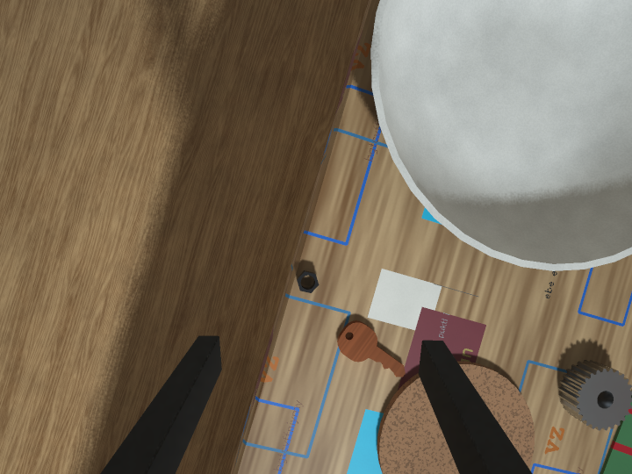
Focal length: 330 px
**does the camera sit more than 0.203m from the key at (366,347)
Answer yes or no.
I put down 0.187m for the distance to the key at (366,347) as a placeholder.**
No

